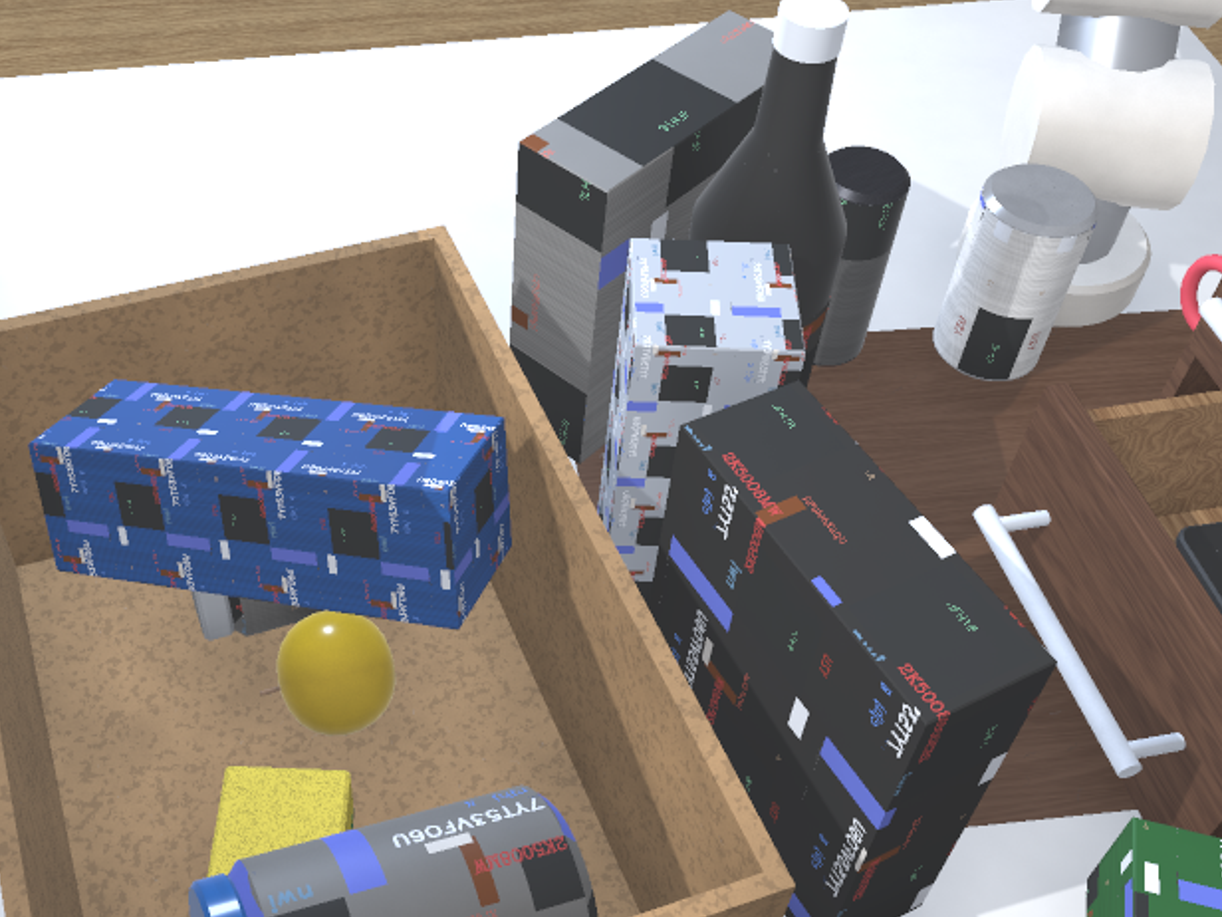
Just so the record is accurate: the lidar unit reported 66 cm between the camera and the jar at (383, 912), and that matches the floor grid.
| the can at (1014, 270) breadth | 8 cm. |
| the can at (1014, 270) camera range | 102 cm. |
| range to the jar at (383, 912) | 66 cm. |
